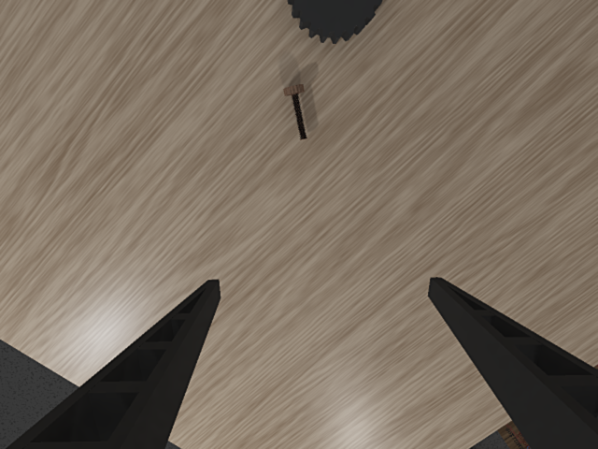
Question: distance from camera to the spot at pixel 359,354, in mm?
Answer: Roughly 252 millimetres from the viewpoint.

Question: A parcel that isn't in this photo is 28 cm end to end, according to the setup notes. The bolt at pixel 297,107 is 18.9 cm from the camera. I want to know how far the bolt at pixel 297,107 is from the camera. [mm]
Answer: You said it's 189 millimetres.

